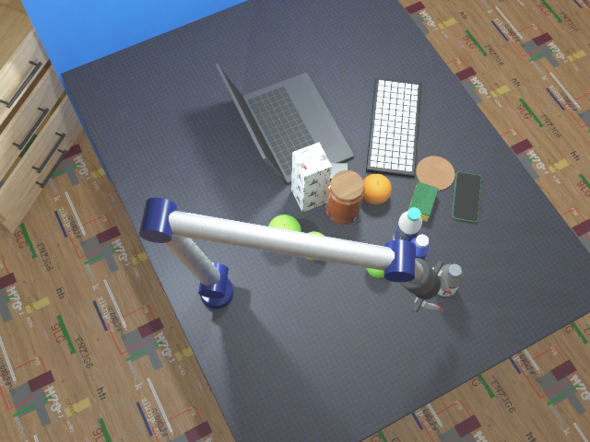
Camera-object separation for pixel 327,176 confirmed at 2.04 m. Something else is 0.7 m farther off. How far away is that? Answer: 2.74 m
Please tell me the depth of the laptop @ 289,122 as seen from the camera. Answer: 2.32 m
